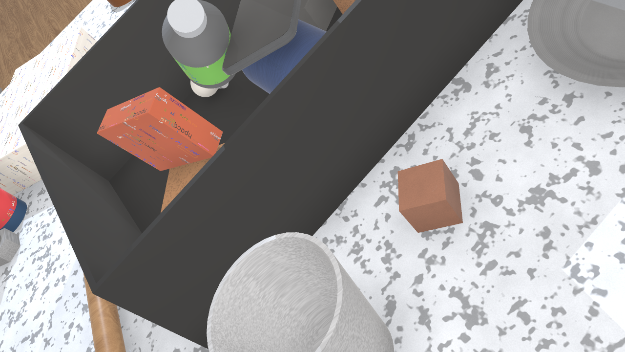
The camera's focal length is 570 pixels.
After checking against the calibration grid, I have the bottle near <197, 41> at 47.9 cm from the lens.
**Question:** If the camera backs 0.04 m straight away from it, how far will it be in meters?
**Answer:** 0.519 m

